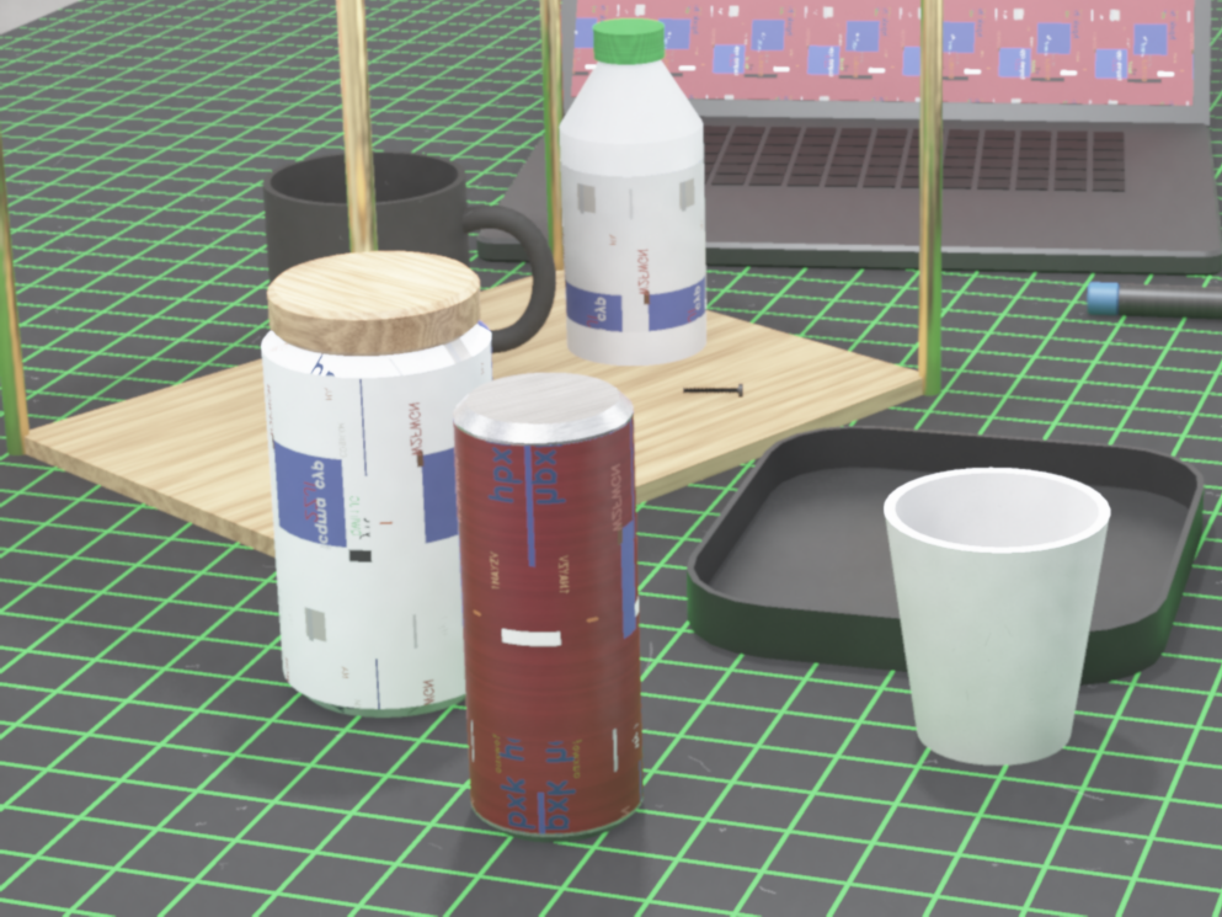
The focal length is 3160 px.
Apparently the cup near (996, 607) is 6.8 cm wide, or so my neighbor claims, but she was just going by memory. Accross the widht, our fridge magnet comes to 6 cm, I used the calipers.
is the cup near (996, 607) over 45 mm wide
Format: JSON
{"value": true}
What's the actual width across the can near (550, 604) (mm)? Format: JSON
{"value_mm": 52}
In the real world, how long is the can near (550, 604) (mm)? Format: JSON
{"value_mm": 140}
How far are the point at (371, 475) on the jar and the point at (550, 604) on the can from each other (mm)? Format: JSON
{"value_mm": 106}
